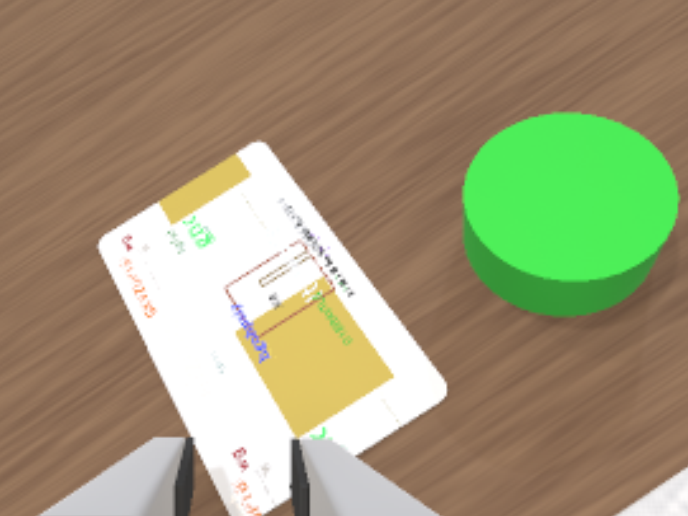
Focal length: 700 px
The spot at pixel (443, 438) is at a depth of 14.9 cm.
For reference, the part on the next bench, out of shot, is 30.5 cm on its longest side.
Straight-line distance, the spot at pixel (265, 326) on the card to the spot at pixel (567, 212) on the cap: 7 cm.
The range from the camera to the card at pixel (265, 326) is 16.5 cm.
